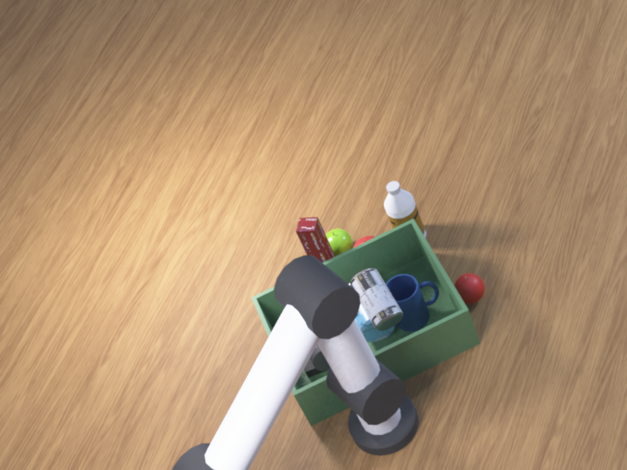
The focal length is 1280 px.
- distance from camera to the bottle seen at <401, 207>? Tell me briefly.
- 9.4 ft.
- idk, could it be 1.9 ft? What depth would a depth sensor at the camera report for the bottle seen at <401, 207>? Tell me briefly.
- 9.4 ft from the camera.
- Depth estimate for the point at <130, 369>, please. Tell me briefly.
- 9.7 ft, roughly.
